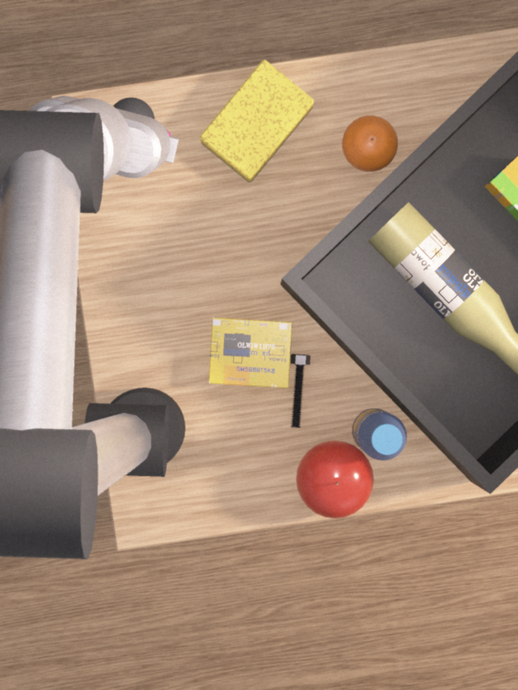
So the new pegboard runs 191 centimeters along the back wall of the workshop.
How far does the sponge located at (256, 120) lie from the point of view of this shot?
137 centimeters.
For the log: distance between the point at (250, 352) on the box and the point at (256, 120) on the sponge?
25 centimeters.
